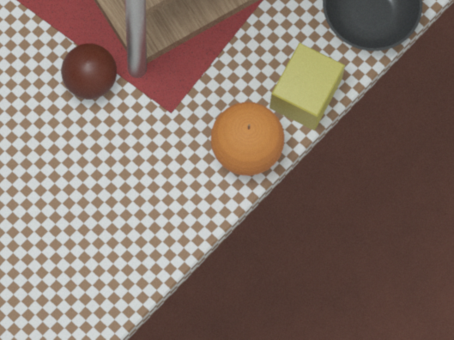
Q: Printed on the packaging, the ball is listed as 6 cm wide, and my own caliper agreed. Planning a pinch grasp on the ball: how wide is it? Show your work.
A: Actual span ≈ 6.0 cm (your figure)
No estimate is needed, so the answer is 6.0 cm.
